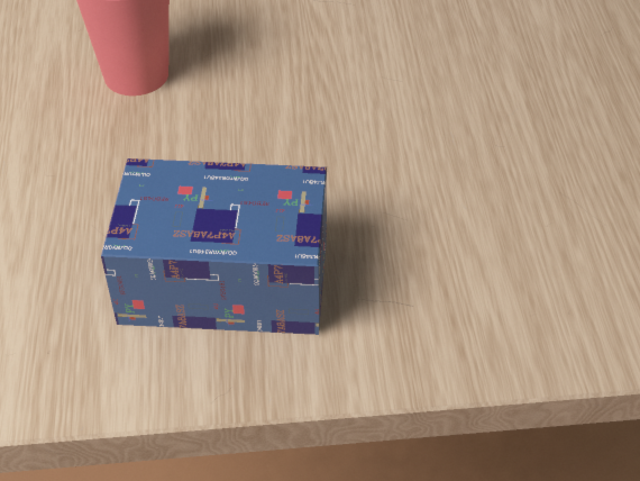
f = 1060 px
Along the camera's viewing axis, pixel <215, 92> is 75 cm out.
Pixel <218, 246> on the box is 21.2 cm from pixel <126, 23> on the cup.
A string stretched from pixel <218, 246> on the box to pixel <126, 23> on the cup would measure 21.2 cm.
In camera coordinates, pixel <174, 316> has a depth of 63 cm.
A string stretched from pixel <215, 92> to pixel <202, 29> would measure 7.8 cm.
